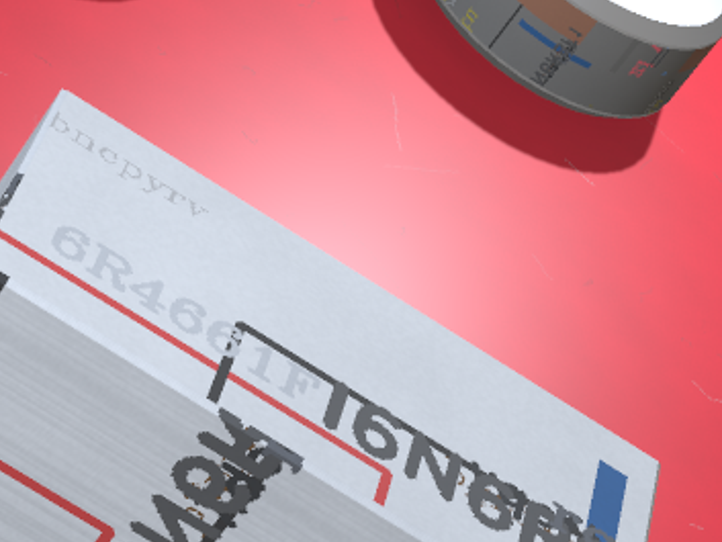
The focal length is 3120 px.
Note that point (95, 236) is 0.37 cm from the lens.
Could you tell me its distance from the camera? Roughly 0.368 m. The 0.37 cm figure must have the wrong number or unit.
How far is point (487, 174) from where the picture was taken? 0.792 m.
